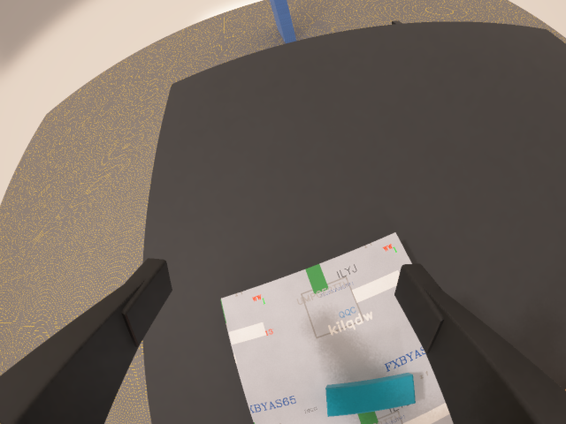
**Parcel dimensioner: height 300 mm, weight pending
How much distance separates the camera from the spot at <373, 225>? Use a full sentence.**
Relative to the camera, the spot at <373, 225> sits at a depth of 195 mm.

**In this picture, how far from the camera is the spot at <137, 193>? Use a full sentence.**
In camera coordinates, the spot at <137, 193> has a depth of 1593 mm.

